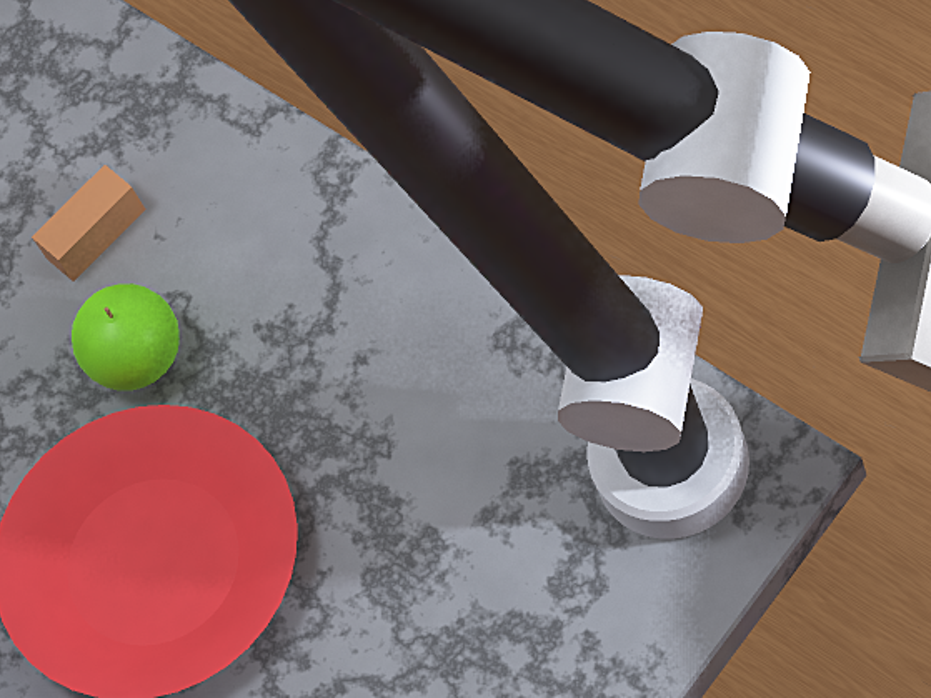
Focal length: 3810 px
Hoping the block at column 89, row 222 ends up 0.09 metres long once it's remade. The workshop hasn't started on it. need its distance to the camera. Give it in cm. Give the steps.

True size ≈ 6.6 cm
Edges: (50, 261), (128, 184)
Apparent size = √((128 − 50)² + (261 − 184)²) = 110 px
Depth = focal length × true size / apparent size = 3810 × 6.6 / 110 = 228.6 cm
